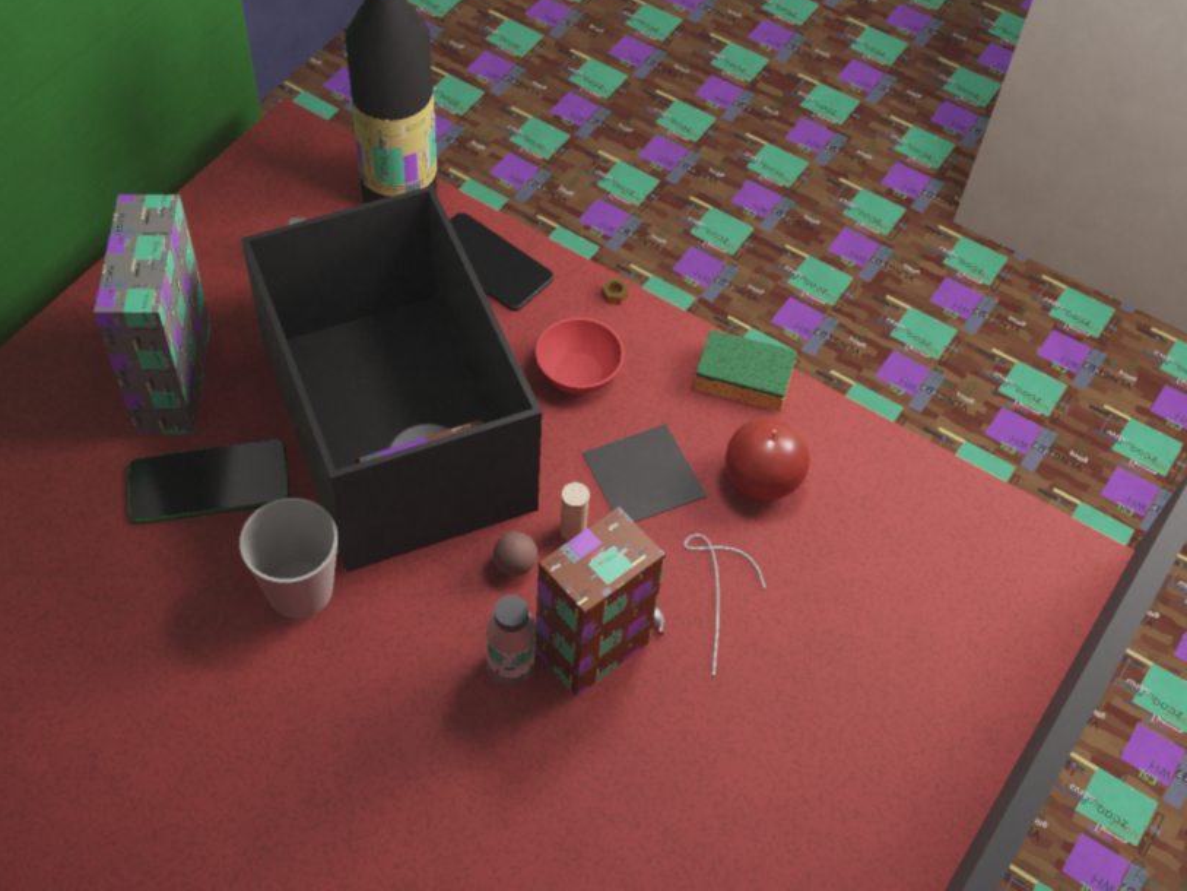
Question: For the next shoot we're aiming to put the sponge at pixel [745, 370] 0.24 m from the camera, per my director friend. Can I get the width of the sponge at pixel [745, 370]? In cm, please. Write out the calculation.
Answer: Distance from the camera ≈ 158.2 cm
Endpoints: (737, 399), (752, 341)
Size in the image = √((752 − 737)² + (399 − 341)²) = 60 px
Focal length ≈ 1520 px
Actual size = distance from the camera × size in the image / focal length = 158.2 × 60 / 1520 = 6.2 cm
